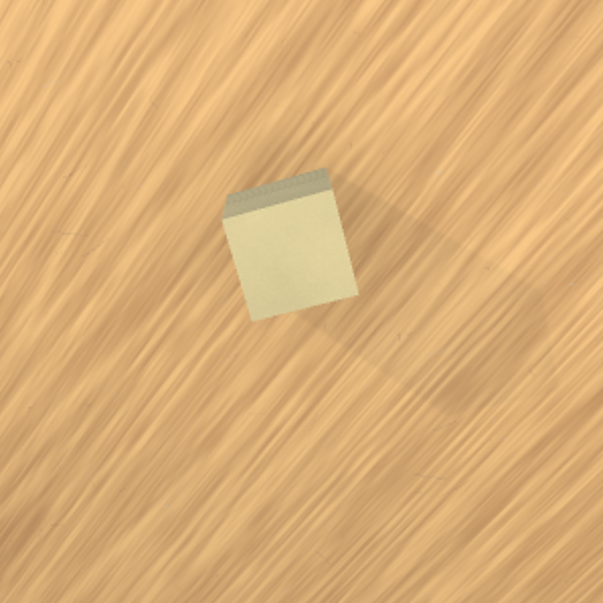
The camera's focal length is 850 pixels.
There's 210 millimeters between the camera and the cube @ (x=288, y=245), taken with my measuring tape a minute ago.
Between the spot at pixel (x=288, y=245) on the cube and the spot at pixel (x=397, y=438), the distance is 80 millimeters.
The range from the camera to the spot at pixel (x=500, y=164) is 233 millimeters.
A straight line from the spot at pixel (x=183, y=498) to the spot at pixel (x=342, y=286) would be 96 millimeters long.
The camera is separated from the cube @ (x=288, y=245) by 210 millimeters.
